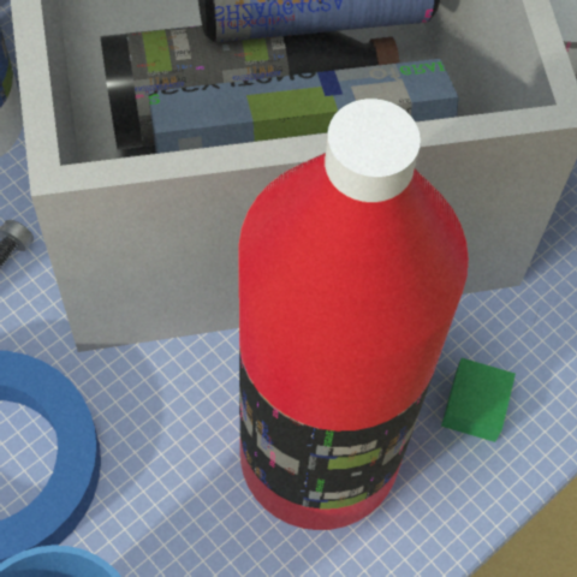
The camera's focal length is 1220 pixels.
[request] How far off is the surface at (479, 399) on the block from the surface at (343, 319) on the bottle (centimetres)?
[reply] 25.2 cm.
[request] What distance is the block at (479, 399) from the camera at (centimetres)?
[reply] 67.4 cm.
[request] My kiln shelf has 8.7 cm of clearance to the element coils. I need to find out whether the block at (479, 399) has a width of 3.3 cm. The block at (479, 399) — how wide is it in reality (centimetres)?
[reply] 3.2 cm.
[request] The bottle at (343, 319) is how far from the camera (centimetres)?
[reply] 43.6 cm.
